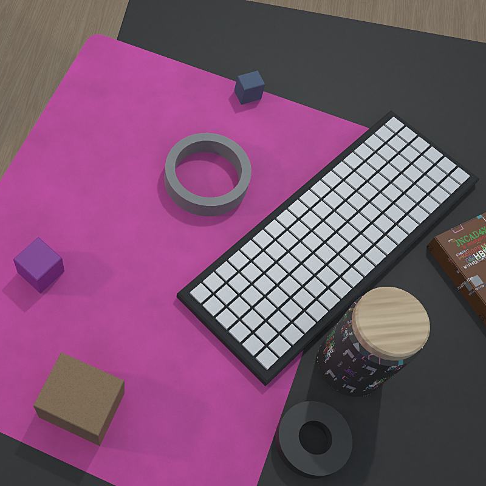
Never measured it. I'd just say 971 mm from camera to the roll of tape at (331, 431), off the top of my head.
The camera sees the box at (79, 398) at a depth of 658 mm.
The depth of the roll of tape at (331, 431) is 679 mm.
